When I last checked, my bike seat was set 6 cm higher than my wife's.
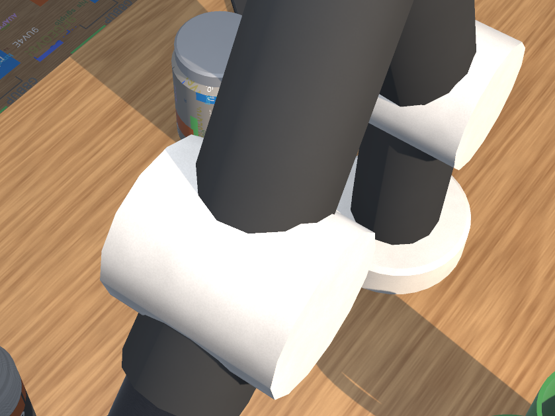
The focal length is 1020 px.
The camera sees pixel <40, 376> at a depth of 73.4 cm.
